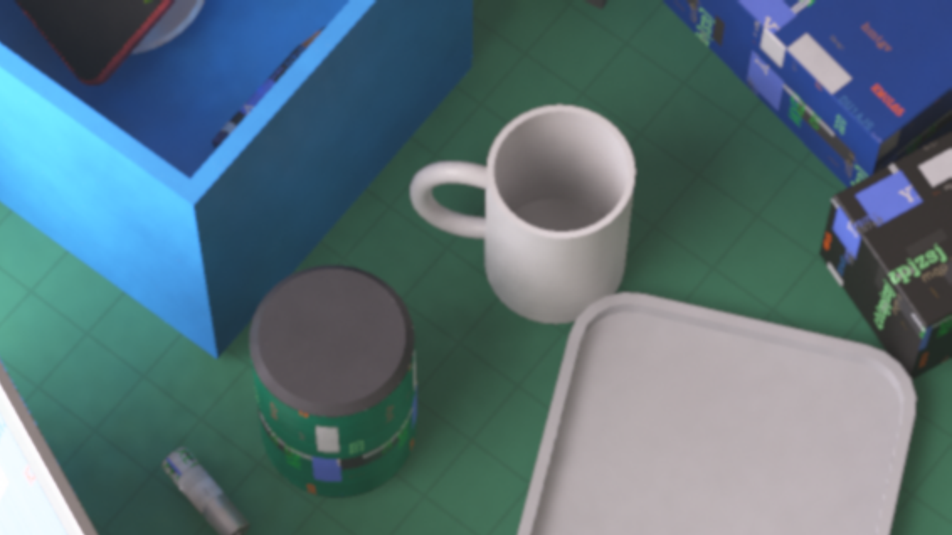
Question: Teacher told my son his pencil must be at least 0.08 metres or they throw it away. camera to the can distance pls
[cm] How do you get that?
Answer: Real span ≈ 7.2 cm
Opposite edges: (254, 383), (413, 379)
Apparent span = √((413 - 254)² + (383 - 379)²) = 159 px
Focal length ≈ 3410 px
Depth = focal length × real span / apparent span = 3410 × 7.2 / 159 = 154.4 cm
